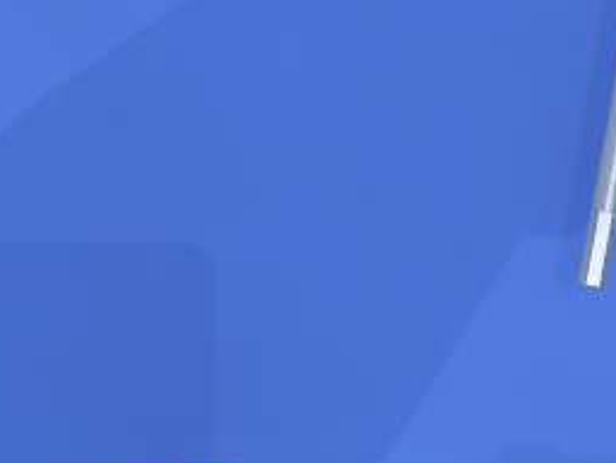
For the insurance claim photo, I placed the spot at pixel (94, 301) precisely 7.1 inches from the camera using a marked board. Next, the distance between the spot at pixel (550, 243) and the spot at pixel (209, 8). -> It comes to 2.4 inches.
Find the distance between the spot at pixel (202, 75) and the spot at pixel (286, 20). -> Straight line: 0.6 inches.
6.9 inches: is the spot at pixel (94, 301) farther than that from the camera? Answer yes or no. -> yes
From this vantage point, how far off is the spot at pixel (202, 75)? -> 6.8 inches.
